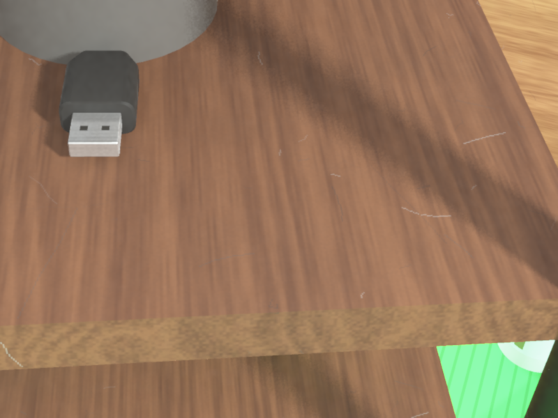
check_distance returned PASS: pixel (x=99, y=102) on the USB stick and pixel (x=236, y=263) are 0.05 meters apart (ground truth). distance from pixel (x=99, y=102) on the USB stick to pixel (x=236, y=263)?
0.05 meters

